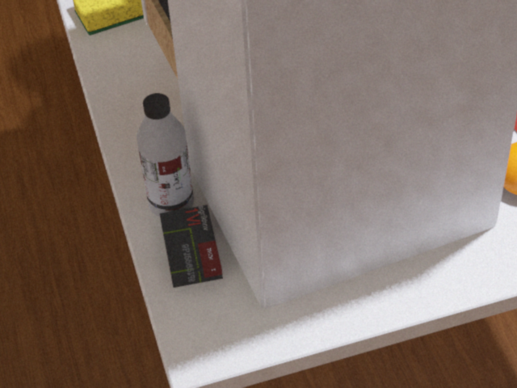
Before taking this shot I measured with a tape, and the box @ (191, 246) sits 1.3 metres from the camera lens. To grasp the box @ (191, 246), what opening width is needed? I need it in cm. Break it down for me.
Distance ≈ 130.0 cm (your figure)
Endpoints: (166, 250), (215, 241)
Apparent size = √((215 − 166)² + (250 − 241)²) = 50 px
Focal length ≈ 1100 px
True size = distance × apparent size ÷ focal length = 130.0 × 50 ÷ 1100 = 5.9 cm
